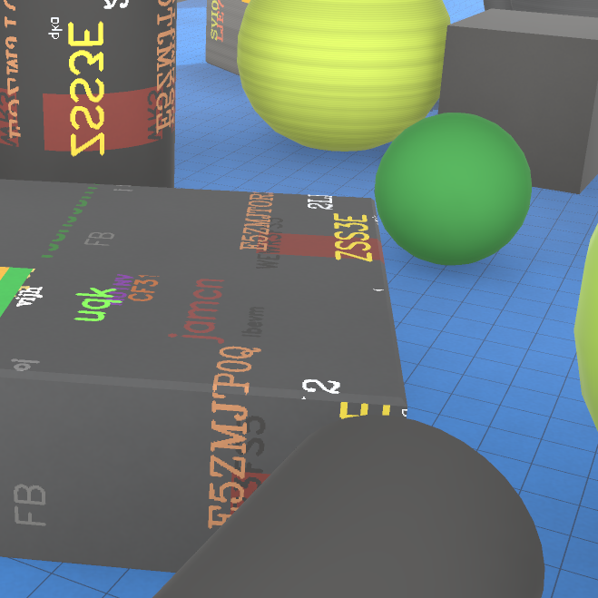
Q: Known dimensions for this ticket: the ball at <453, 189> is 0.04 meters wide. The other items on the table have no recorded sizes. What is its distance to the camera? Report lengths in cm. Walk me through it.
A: Physical size = 4.0 cm, as given
Endpoints: (375, 189), (531, 189)
Apparent size = 531 - 375 = 156 px
Focal length: about 1060 px
Depth = focal length * physical size / apparent size = 1060 * 4.0 / 156 = 27.2 cm
